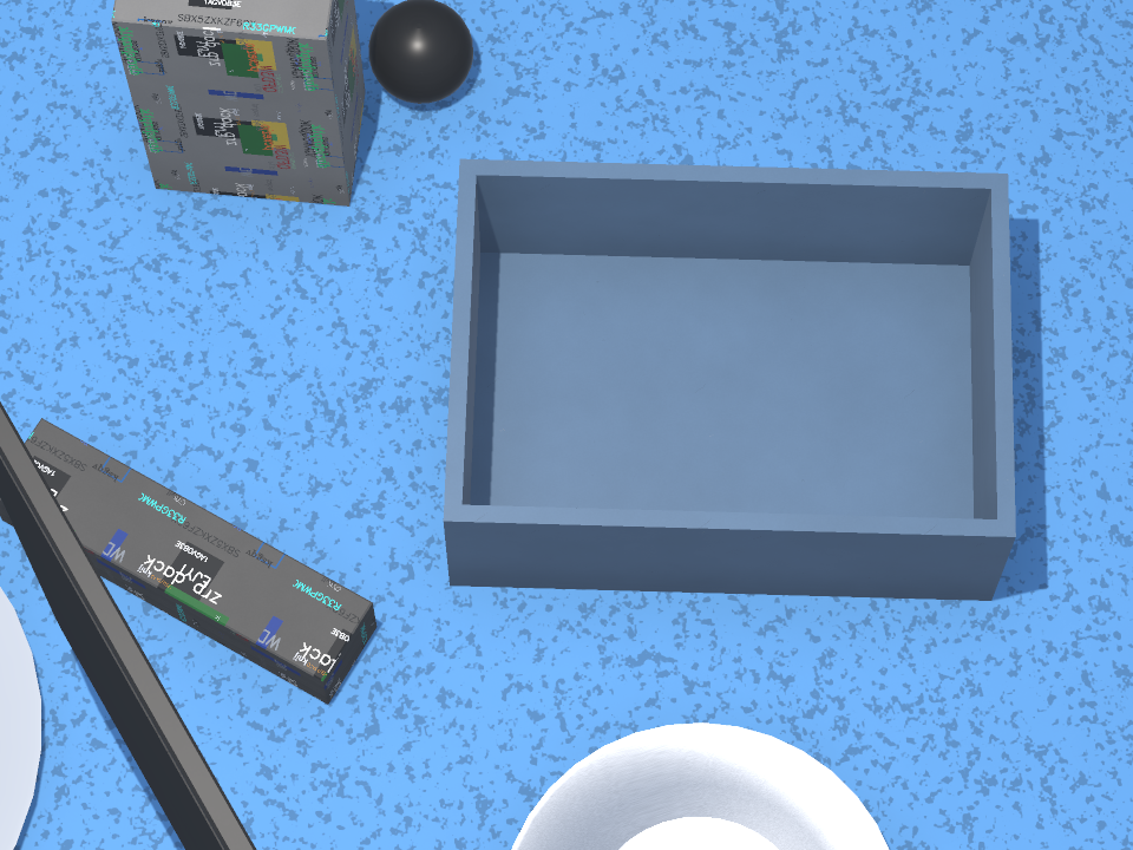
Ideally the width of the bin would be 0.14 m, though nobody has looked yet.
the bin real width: 0.25 m
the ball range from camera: 1.59 m
